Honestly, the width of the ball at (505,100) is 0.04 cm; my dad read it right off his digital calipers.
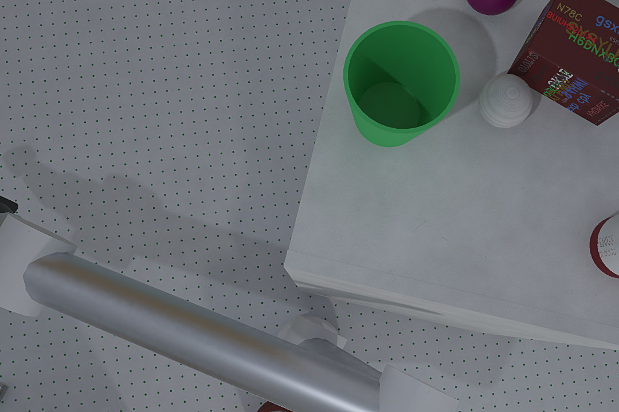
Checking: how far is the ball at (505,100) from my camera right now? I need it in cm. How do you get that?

0.04 cm can't be right, so I'll go by the picture.
Real size ≈ 3.9 cm
Edge pixels: (478, 100), (532, 100)
Apparent size = 532 − 478 = 54 px
Focal length ≈ 690 px
Depth = focal length × real size ÷ apparent size = 690 × 3.9 ÷ 54 = 49.8 cm
